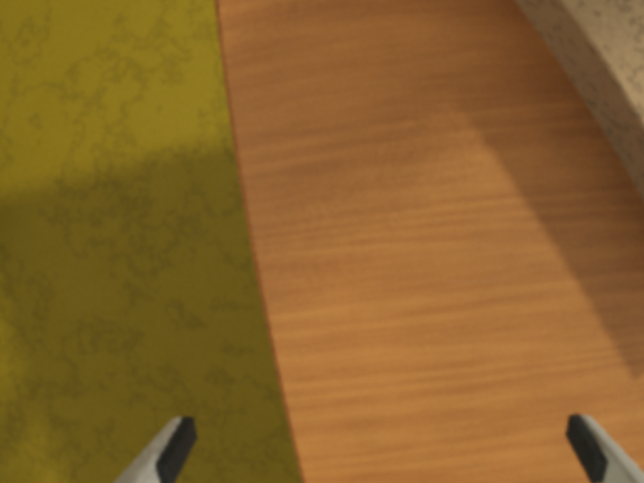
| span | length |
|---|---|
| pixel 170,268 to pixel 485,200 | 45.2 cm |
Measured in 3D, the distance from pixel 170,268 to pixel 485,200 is 45.2 cm.
